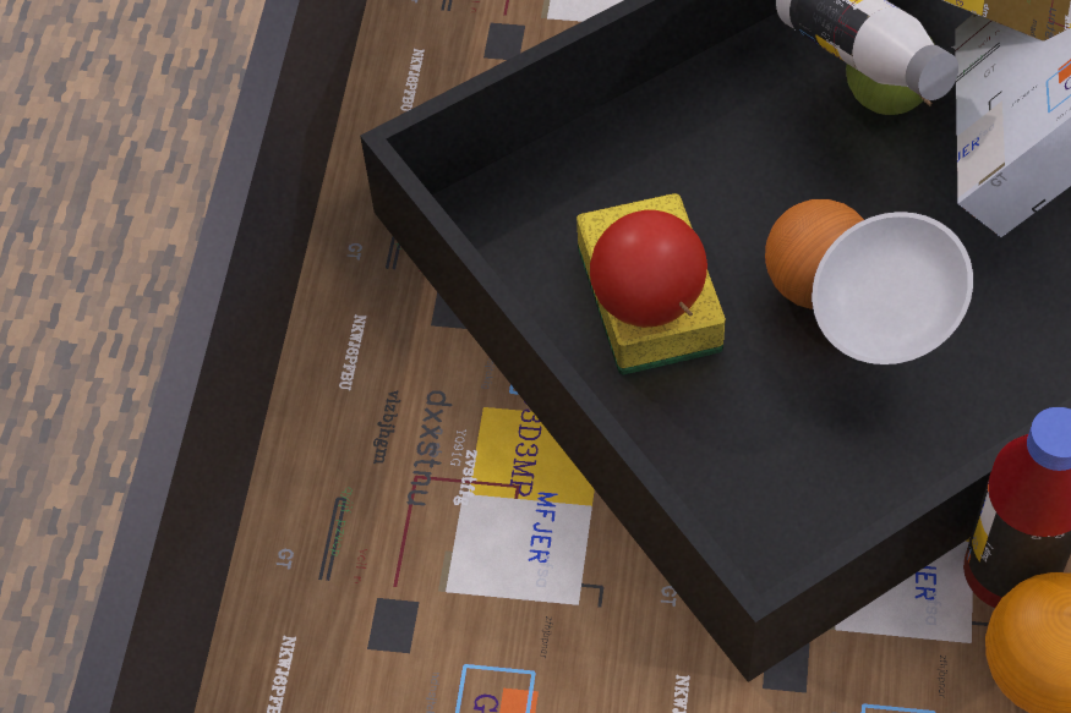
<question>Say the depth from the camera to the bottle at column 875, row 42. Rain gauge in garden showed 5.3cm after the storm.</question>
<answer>117.1cm</answer>
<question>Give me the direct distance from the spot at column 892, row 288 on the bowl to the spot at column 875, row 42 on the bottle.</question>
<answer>15.7cm</answer>
